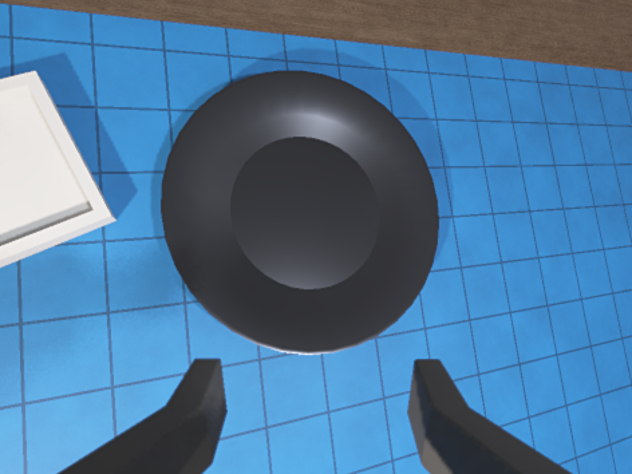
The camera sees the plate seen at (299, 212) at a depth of 30.8 cm.
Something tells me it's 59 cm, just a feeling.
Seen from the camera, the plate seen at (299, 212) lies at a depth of 30.8 cm.
